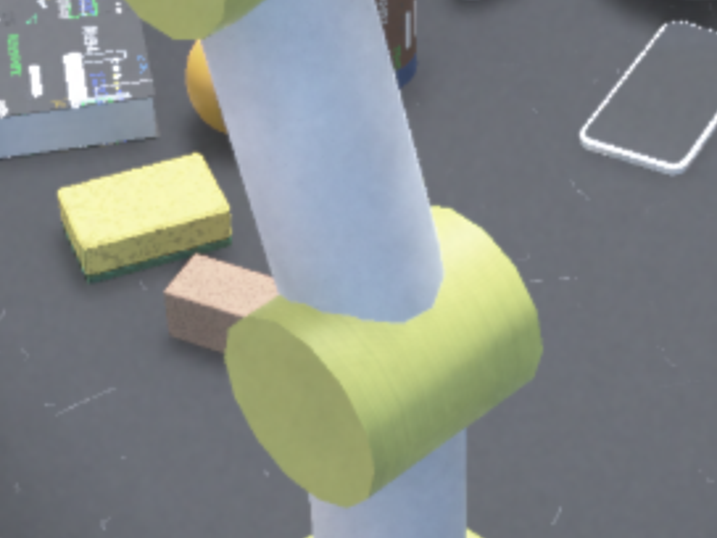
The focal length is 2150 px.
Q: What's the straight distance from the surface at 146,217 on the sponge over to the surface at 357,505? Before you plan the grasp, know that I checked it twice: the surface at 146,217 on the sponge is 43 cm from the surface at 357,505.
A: It comes to 43 cm.
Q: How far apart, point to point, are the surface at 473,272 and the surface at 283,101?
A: It comes to 14.3 cm.
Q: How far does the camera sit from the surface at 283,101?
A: 97.1 cm from the camera.
